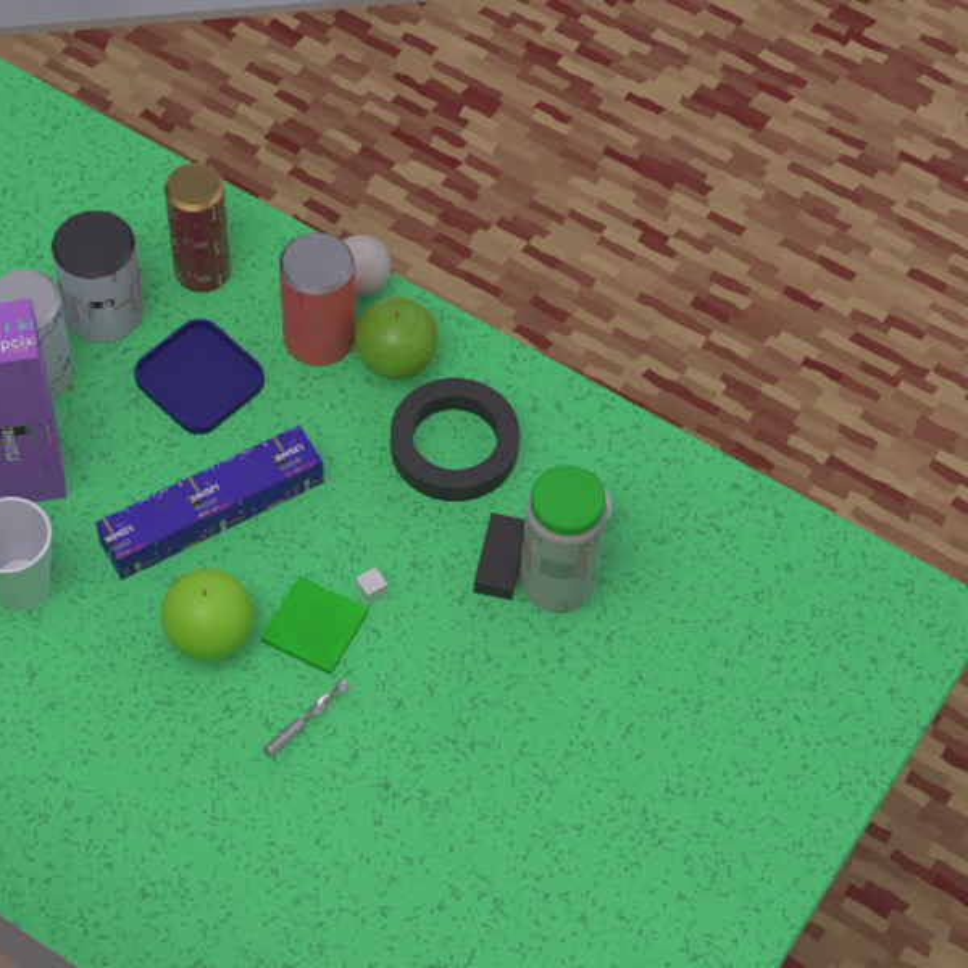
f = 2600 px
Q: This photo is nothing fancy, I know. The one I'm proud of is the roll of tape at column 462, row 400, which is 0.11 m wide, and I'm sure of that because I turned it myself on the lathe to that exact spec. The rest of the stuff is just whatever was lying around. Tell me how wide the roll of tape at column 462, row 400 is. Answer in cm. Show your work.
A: Physical size = 11.0 cm (your figure)
Answer: 11.0 cm
